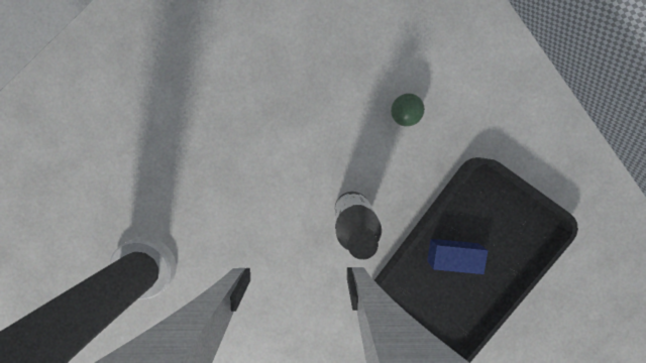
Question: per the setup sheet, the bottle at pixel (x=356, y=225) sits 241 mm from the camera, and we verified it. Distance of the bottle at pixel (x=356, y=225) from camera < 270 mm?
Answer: yes

